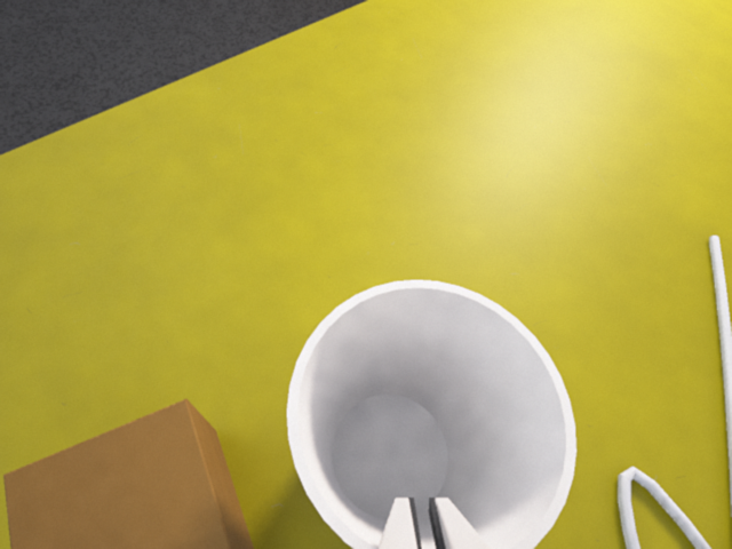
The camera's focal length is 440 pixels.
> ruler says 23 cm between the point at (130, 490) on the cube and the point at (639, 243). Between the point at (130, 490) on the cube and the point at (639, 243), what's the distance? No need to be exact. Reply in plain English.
In the real scene, the point at (130, 490) on the cube and the point at (639, 243) are separated by 23 cm, point to point.
